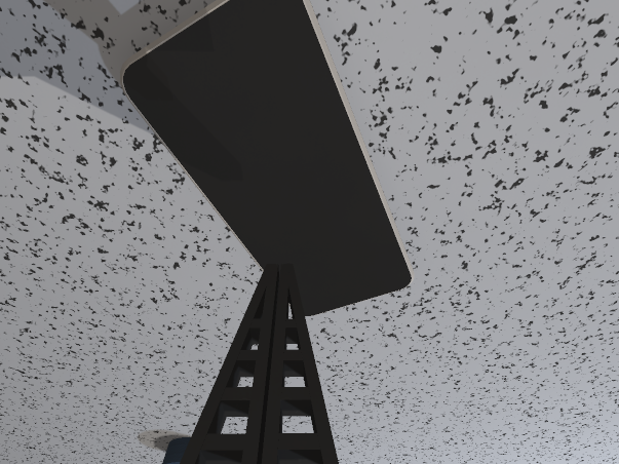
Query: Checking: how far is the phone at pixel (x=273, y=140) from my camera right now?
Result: Roughly 0.13 m from the viewpoint.
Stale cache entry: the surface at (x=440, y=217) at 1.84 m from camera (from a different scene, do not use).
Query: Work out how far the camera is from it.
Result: Roughly 0.16 m from the viewpoint.
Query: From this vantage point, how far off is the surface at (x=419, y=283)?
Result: 0.19 m or so.
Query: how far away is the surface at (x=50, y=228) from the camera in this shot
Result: 0.17 m or so.
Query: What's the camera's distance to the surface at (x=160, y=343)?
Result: It's roughly 0.23 m from the lens.
